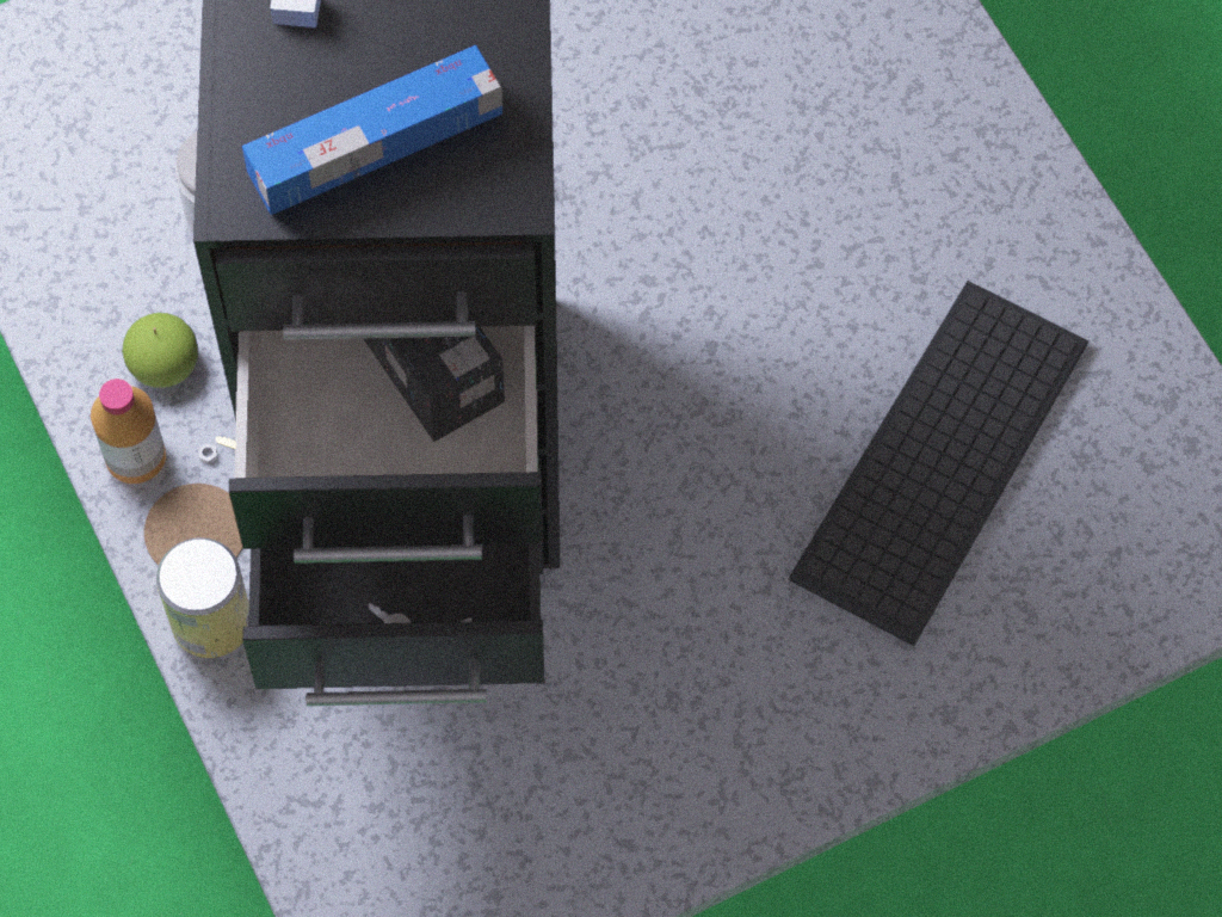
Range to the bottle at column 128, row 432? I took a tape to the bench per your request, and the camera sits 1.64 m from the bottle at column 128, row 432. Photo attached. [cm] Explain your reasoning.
Distance = 164.0 cm (given)
So the depth is 164.0 cm.
